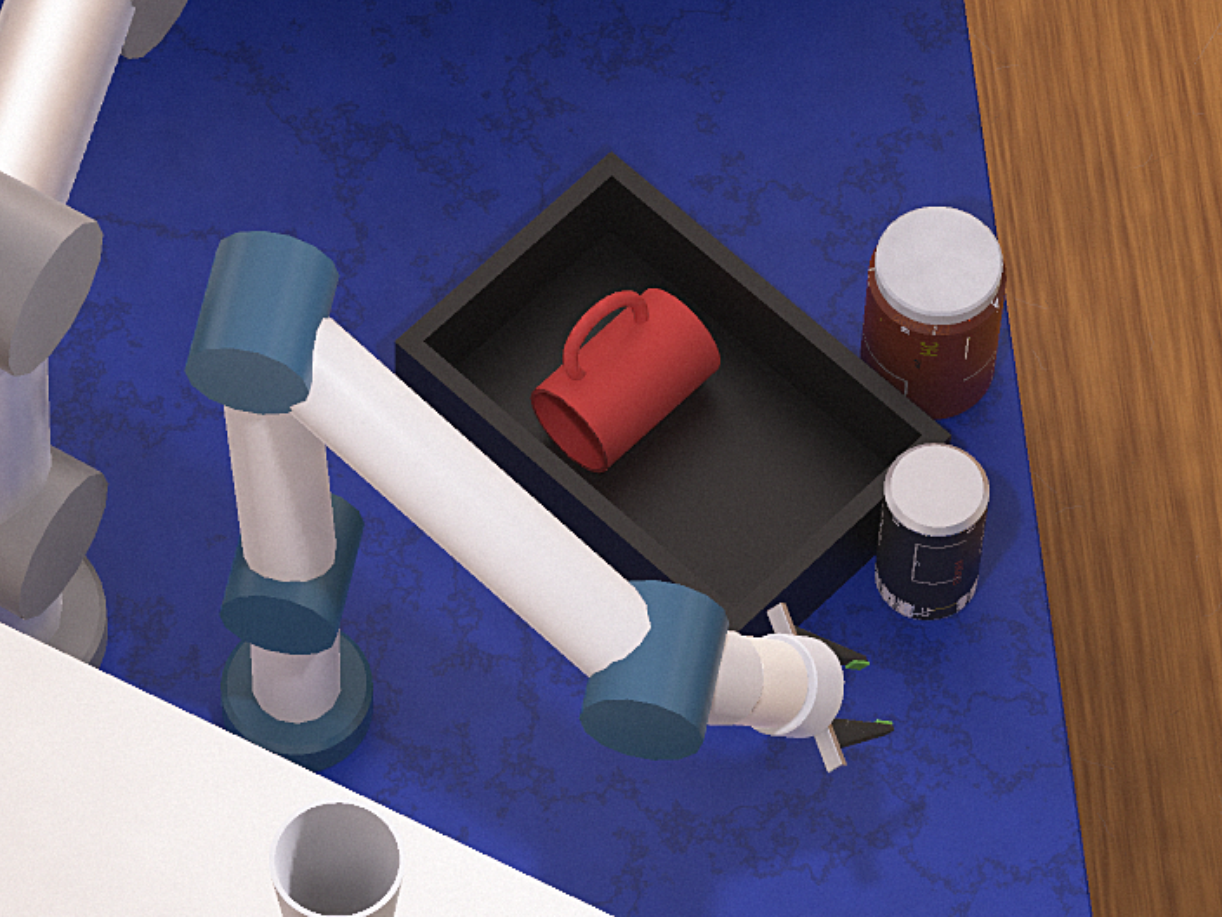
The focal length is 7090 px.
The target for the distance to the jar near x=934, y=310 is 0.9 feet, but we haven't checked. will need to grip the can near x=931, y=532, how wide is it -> 0.2 feet
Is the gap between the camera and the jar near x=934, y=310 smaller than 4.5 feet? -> No
